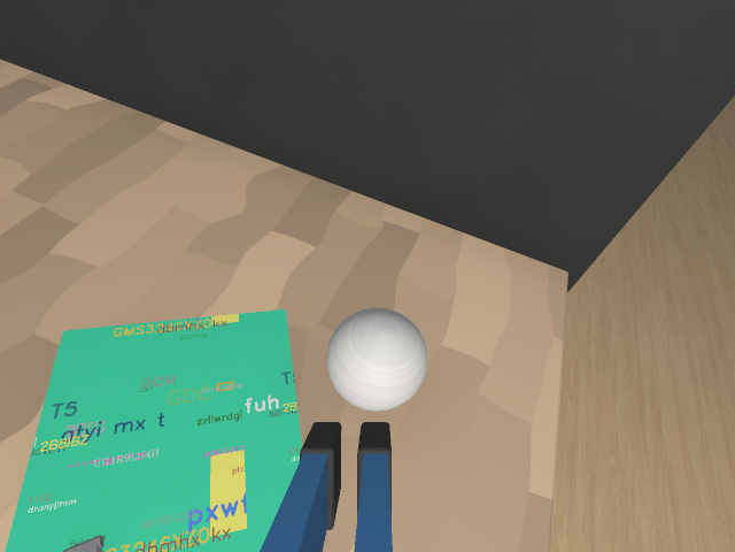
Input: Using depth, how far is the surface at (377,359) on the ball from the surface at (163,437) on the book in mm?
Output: 112 millimeters
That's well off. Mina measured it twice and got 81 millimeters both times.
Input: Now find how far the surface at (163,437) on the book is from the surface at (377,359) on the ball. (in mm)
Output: 81 millimeters
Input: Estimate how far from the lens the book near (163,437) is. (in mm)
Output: 149 millimeters
